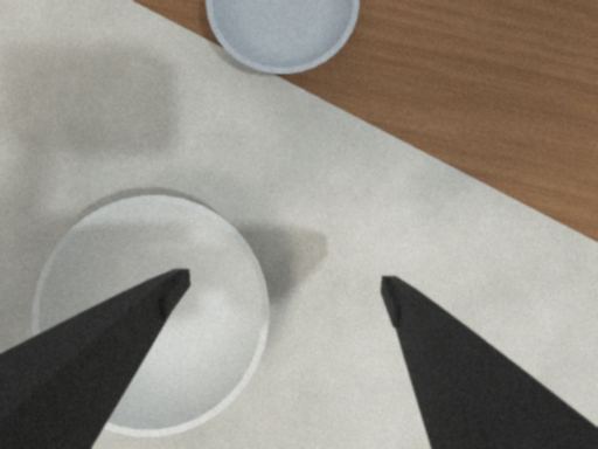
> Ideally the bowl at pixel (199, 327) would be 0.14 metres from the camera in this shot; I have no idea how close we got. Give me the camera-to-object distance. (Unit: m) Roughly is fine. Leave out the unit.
0.18
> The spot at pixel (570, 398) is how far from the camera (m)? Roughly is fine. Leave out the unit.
0.19
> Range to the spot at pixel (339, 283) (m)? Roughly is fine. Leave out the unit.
0.19
